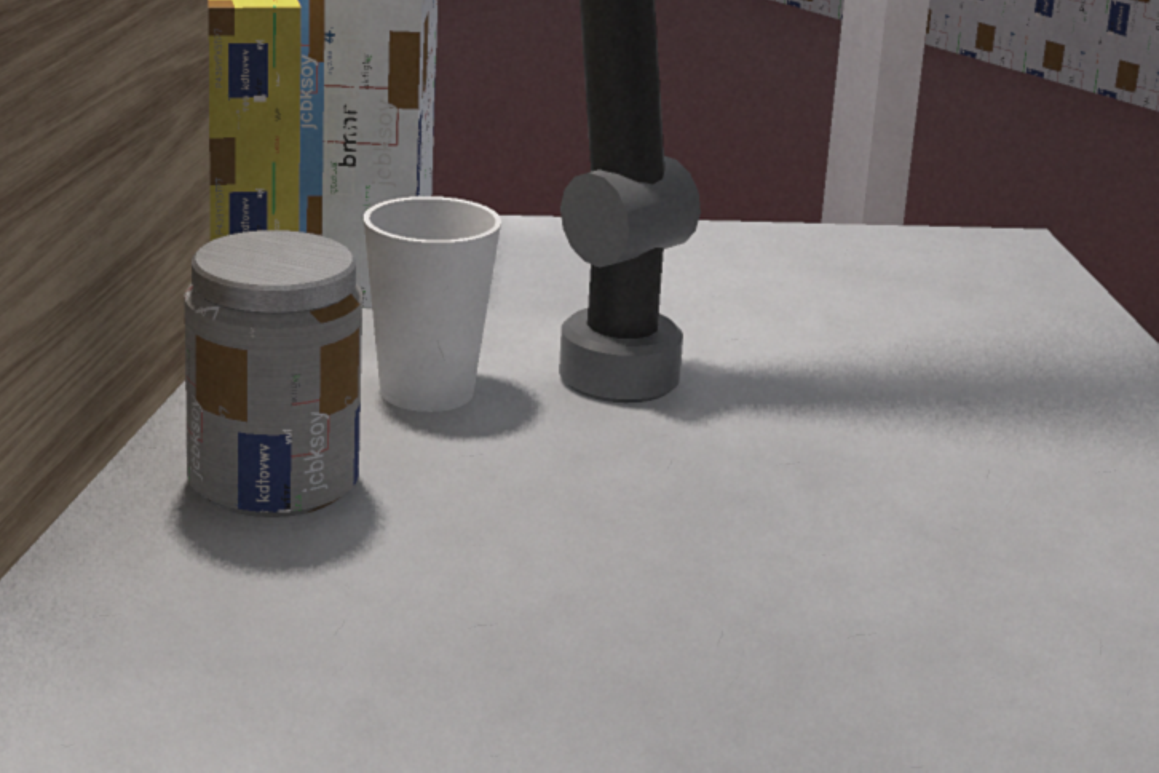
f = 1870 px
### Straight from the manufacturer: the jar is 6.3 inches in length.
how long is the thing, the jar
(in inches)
6.3

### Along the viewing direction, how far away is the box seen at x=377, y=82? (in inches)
50.4

